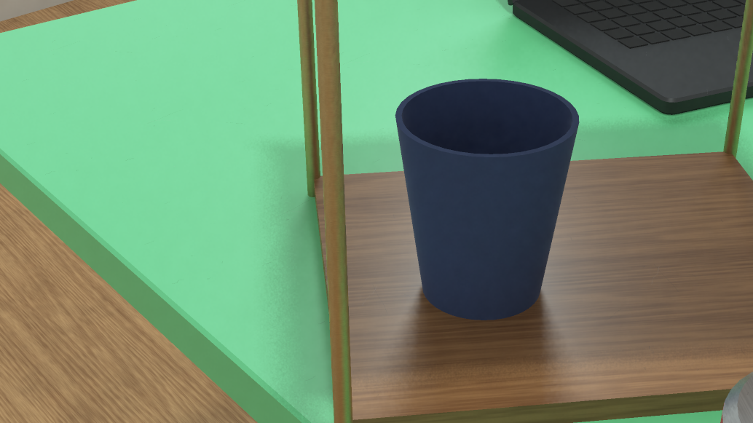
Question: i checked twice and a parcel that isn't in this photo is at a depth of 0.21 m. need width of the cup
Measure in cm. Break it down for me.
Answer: Distance from the camera ≈ 56.4 cm
Edges: (410, 210), (564, 186)
Span in pixels = sqrt((564 - 410)^2 + (210 - 186)^2) = 156 px
Focal length ≈ 1210 px
True span = distance from the camera * span in pixels / focal length = 56.4 * 156 / 1210 = 7.3 cm
